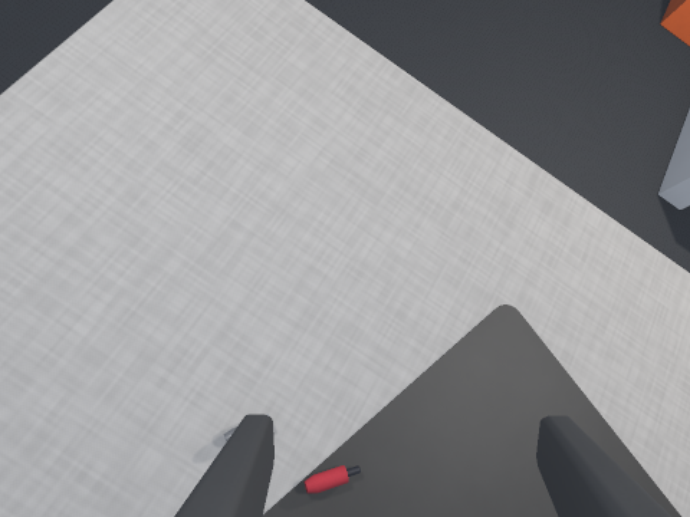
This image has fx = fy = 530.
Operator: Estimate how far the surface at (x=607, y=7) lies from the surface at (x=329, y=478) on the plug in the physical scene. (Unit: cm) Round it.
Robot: 174
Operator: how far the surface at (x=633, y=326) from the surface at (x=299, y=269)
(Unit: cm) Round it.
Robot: 32
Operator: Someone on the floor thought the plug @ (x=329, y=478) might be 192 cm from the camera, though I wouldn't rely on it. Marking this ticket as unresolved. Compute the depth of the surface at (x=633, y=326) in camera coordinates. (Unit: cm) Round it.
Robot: 48
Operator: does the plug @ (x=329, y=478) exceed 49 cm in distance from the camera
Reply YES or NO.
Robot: NO
